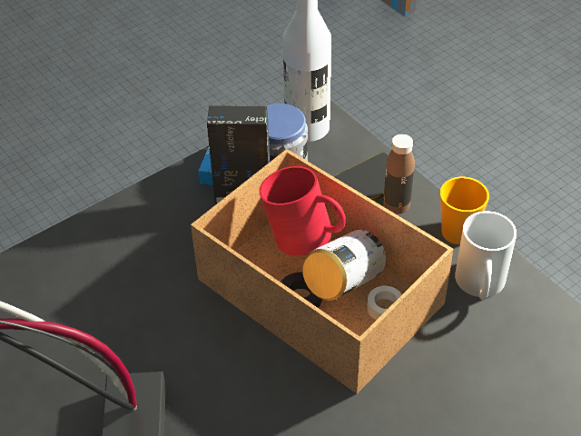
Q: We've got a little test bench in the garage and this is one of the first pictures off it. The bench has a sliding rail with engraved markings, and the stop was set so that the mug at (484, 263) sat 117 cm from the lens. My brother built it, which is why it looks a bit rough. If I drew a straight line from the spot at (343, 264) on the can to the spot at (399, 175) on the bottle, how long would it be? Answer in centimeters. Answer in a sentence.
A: Between the spot at (343, 264) on the can and the spot at (399, 175) on the bottle, the distance is 18 cm.
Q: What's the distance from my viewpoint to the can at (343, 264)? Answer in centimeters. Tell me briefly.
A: The depth at the can at (343, 264) is 114 cm.
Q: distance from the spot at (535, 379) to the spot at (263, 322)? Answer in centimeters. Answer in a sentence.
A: From the spot at (535, 379) to the spot at (263, 322) it is 33 cm.
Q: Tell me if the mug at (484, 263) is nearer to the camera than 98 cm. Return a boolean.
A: False
